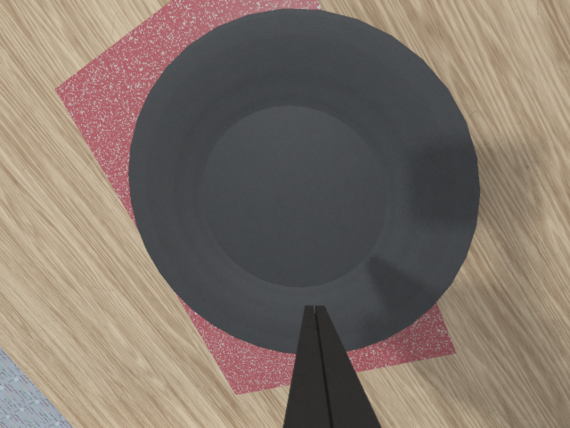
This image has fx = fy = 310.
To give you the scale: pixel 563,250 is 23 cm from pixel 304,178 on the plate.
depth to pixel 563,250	26.1 cm
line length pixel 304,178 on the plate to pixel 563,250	23 cm
